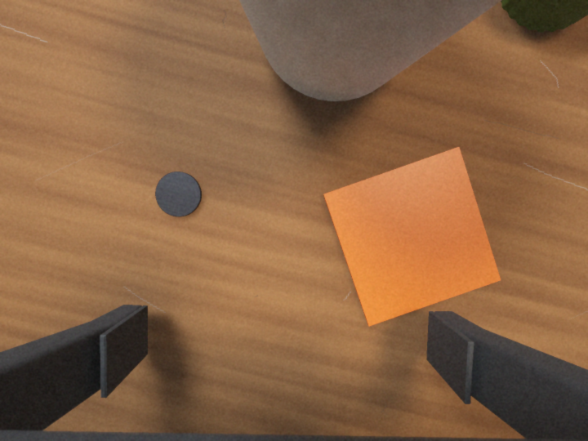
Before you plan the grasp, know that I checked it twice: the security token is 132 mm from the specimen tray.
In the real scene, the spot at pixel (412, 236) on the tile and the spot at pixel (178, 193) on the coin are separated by 97 mm, point to point.
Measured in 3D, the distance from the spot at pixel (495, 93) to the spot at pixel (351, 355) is 124 mm.
